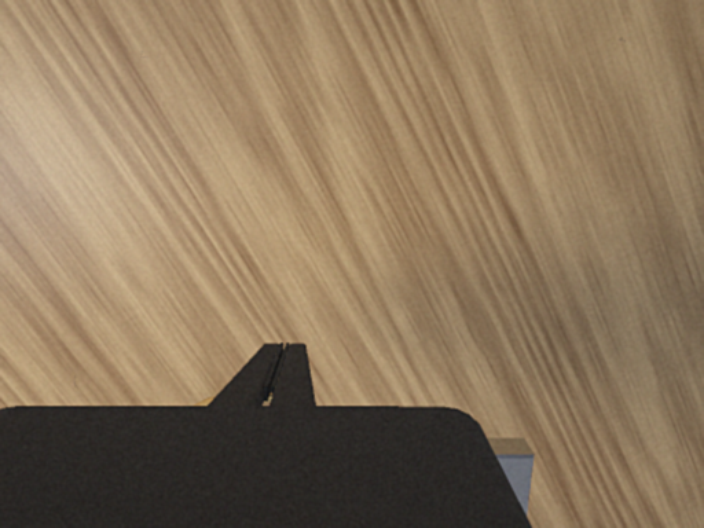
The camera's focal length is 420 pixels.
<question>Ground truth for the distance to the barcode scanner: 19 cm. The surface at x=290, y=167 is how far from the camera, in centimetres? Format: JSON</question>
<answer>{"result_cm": 16.3}</answer>
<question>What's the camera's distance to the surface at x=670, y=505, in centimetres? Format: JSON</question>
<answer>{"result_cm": 20.8}</answer>
